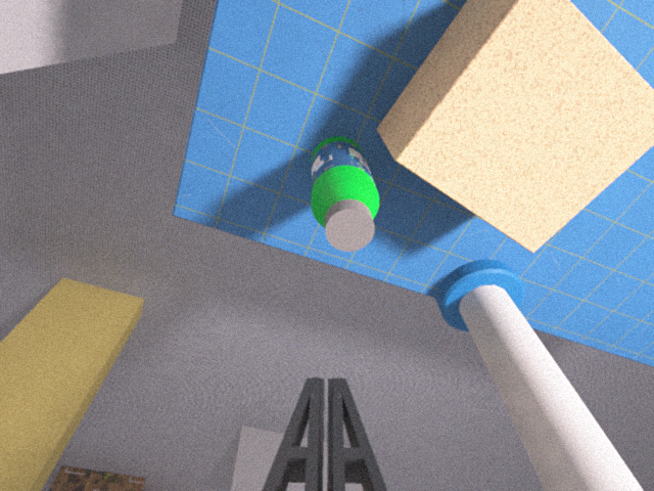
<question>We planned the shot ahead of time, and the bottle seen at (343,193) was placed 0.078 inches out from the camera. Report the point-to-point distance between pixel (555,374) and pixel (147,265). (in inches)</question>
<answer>59.7 inches.</answer>
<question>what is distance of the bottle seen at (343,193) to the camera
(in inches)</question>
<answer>That 0.078 inches doesn't fit this picture. I'd estimate 8.9 inches.</answer>
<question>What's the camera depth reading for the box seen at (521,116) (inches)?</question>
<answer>8.9 inches.</answer>
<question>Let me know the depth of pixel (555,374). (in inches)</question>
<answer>11 inches.</answer>
